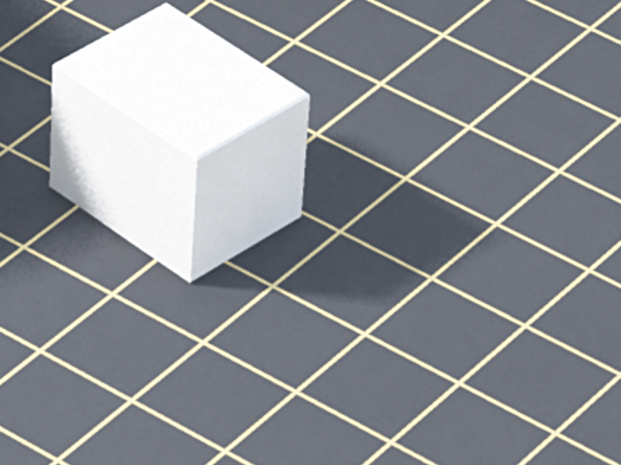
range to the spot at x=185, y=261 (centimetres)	114
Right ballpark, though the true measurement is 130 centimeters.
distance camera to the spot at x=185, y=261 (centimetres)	130
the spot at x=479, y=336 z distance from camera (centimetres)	129
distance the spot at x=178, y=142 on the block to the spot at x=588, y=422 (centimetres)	14
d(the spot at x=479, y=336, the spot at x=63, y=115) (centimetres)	13
